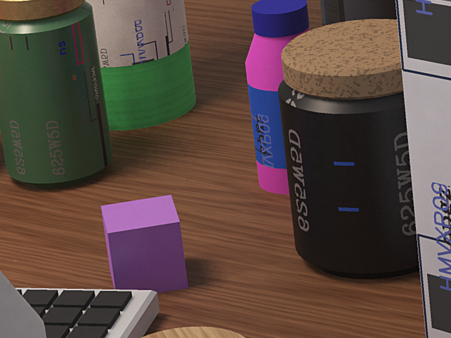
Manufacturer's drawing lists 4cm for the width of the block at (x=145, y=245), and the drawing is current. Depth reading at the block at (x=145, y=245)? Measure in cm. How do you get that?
True span ≈ 4.0 cm (from the question)
Edges: (107, 251), (182, 241)
Span in pixels = √((182 − 107)² + (251 − 241)²) = 76 px
Focal length ≈ 2330 px
Depth = focal length × true span / span in pixels = 2330 × 4.0 / 76 = 122.6 cm
